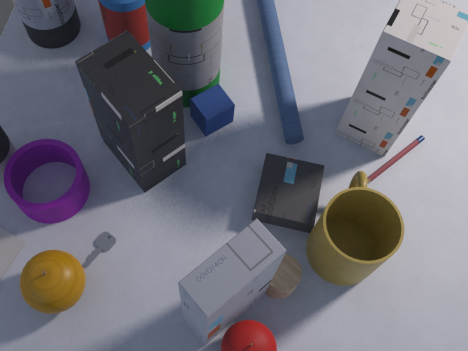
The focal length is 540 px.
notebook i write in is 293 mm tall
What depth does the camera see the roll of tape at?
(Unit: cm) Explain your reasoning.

Real size ≈ 8.8 cm
Edge pixels: (12, 198), (82, 163)
Size in the image = √((82 − 12)² + (198 − 163)²) = 78 px
Depth = focal length × real size ÷ size in the image = 540 × 8.8 ÷ 78 = 60.9 cm
